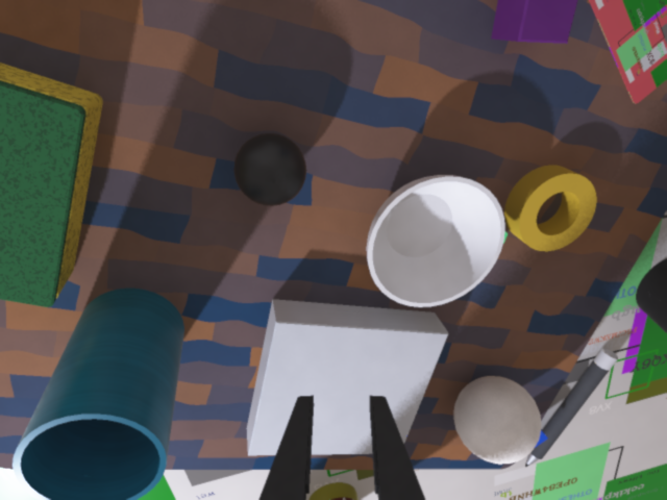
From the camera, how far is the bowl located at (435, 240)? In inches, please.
12.4

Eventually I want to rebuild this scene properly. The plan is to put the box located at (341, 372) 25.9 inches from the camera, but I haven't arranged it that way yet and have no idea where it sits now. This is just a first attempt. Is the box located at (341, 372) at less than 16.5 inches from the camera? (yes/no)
Yes

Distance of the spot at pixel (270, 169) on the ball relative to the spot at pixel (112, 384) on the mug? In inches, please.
5.1

